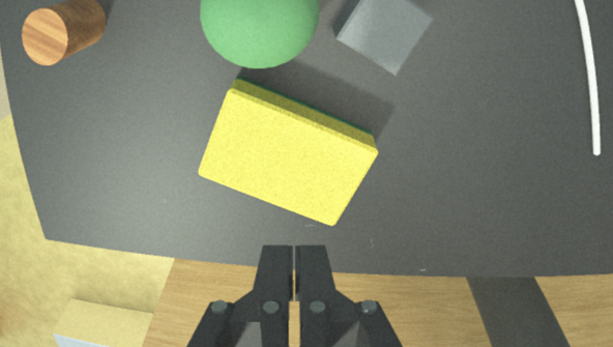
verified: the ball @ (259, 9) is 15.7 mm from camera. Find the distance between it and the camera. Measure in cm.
About 15.7 cm, going by the photo. Is 15.7 mm a typo?
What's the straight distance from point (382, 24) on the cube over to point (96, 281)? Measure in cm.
Approx. 156.1 cm
